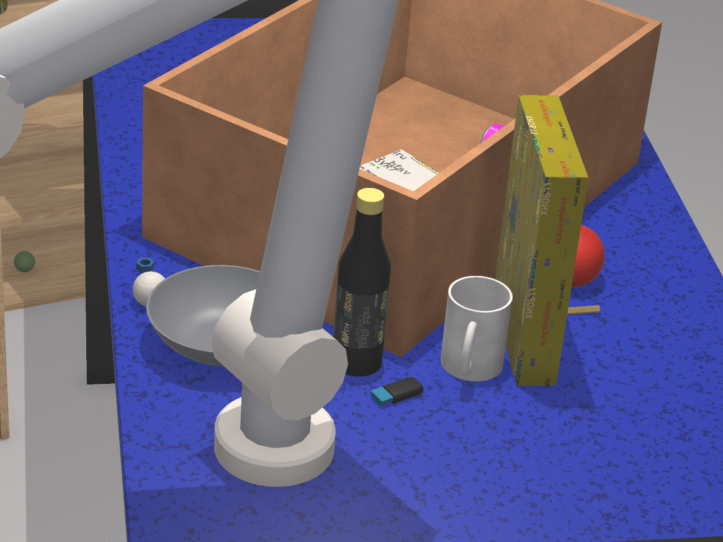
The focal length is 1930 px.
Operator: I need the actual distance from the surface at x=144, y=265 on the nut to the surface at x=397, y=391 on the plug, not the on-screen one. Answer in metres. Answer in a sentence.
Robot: Measured point to point, the surface at x=144, y=265 on the nut and the surface at x=397, y=391 on the plug are 0.39 m apart.
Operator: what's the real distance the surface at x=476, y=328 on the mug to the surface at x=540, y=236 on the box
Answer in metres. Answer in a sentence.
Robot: The surface at x=476, y=328 on the mug and the surface at x=540, y=236 on the box are 0.14 m apart.
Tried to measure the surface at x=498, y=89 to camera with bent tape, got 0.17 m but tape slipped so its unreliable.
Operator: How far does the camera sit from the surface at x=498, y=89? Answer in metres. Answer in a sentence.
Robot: In camera coordinates, the surface at x=498, y=89 has a depth of 2.79 m.
